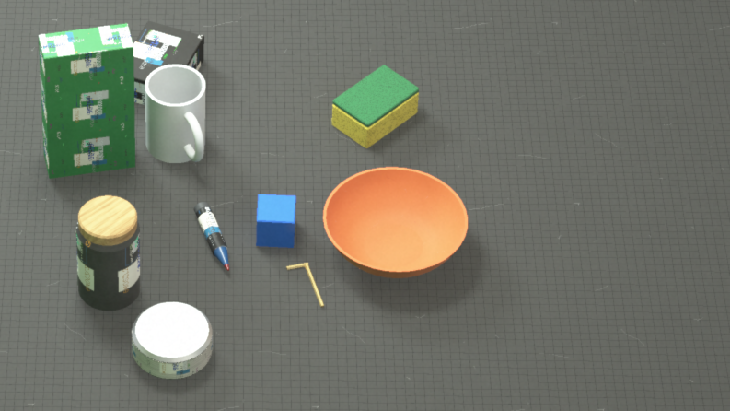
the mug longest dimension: 0.1 m
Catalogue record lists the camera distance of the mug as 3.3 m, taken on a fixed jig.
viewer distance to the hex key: 3.2 m
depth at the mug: 3.3 m
